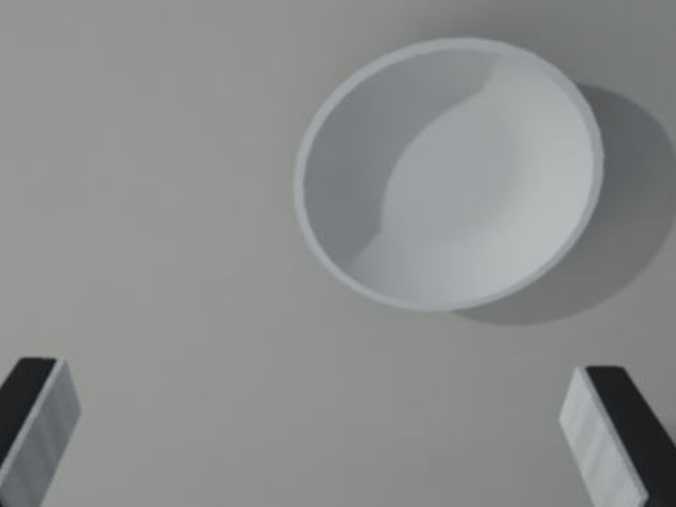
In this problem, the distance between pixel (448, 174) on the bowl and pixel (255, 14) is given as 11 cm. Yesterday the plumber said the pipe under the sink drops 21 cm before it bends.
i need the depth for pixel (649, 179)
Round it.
Depth: 28 cm.
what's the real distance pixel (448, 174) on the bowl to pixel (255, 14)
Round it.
It's 11 cm, as stated.
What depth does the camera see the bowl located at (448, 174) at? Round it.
28 cm from the camera.
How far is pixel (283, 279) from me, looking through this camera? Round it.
32 cm.
